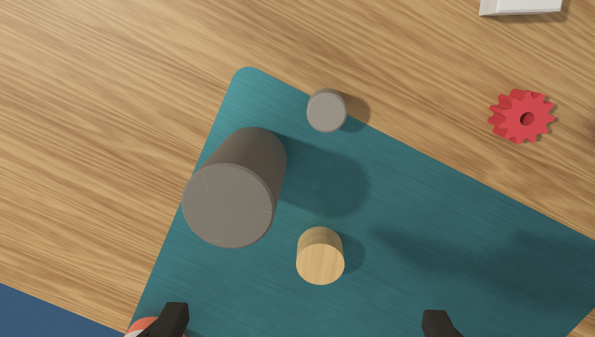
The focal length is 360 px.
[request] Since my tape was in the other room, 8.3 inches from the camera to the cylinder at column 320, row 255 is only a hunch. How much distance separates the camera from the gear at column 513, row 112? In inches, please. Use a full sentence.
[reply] The camera is separated from the gear at column 513, row 112 by 9 inches.
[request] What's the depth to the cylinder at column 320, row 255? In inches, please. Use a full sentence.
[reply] The cylinder at column 320, row 255 sits 10.2 inches from the camera.
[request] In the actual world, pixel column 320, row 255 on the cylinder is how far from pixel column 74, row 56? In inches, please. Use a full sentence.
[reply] As the crow flies, pixel column 320, row 255 on the cylinder to pixel column 74, row 56 is 8.7 inches.
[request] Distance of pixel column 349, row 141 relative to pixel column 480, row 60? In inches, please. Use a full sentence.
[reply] The 3D distance between pixel column 480, row 60 and pixel column 349, row 141 comes to 3.9 inches.
